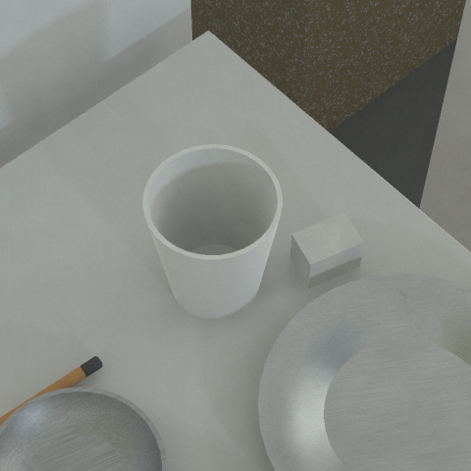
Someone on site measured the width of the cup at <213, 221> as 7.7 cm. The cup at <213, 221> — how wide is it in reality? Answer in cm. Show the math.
Actual size: about 7.7 cm (as stated)
There's nothing to calculate: the width is 7.7 cm.
